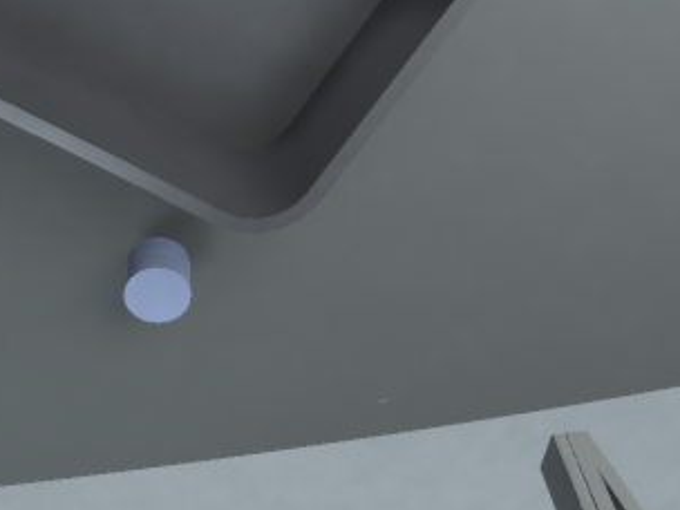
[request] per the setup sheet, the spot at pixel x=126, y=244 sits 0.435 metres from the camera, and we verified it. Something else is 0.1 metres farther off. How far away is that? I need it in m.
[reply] 0.535 metres
